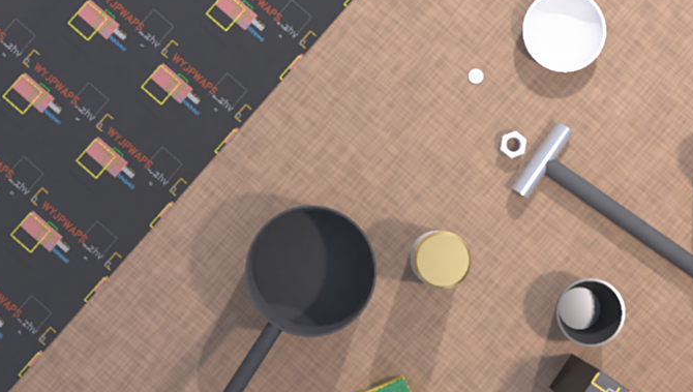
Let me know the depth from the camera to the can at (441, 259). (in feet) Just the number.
4.6

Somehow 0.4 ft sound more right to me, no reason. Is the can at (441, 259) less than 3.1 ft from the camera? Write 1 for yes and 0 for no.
0

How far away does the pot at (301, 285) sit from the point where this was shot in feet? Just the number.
4.9

